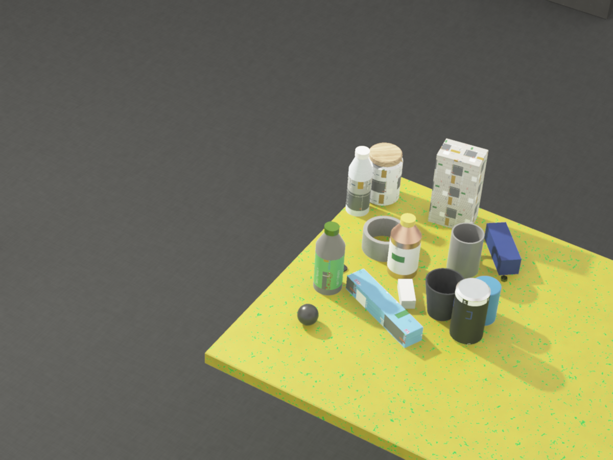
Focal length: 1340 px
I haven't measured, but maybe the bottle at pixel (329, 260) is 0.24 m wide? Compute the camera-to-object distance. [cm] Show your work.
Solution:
Physical size ≈ 5.7 cm
Edge pixels: (314, 257), (343, 259)
Size in pixels = √((343 - 314)² + (259 - 257)²) = 29 px
Depth = focal length · physical size / size in pixels = 1340 · 5.7 / 29 = 263.4 cm
